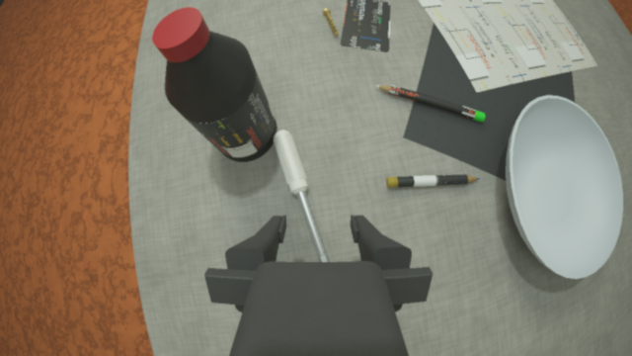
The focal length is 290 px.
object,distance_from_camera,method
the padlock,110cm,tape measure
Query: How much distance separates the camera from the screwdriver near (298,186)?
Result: Approximately 23.7cm
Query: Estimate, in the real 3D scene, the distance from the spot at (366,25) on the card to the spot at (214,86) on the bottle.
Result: Approximately 22.1cm
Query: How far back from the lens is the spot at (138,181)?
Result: Approximately 26.2cm
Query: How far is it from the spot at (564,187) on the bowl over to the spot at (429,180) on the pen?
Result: Approximately 17.7cm
